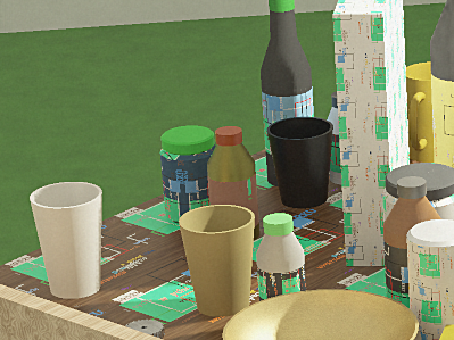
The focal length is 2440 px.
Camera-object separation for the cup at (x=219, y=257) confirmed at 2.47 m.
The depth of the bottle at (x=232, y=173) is 2.65 m.
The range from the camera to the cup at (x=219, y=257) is 2.47 m.
